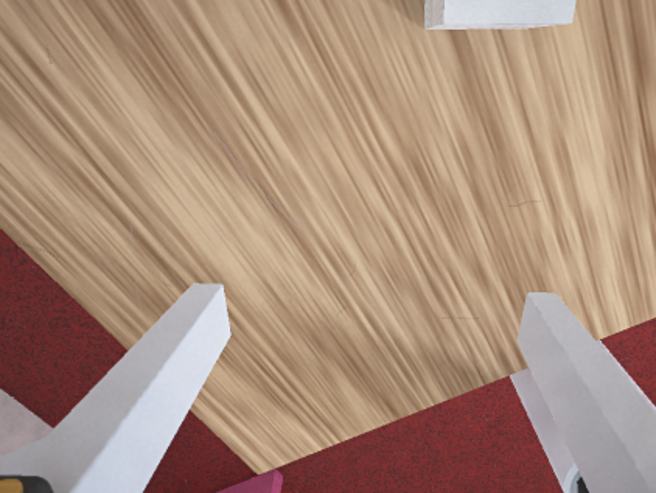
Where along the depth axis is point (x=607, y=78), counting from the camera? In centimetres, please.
16.6 centimetres
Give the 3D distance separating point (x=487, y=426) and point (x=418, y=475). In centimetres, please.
38.1 centimetres
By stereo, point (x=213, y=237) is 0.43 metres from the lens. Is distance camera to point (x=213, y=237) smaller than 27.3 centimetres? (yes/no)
No
